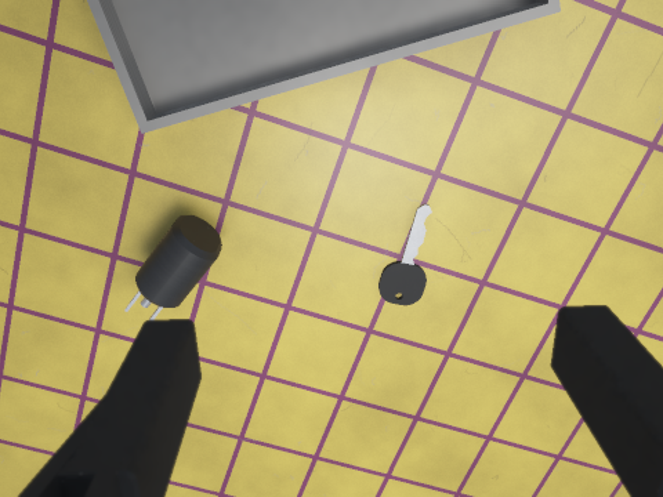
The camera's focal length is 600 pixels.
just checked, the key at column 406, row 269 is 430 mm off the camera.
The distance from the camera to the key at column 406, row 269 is 430 mm.
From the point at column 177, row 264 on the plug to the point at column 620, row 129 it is 303 mm.
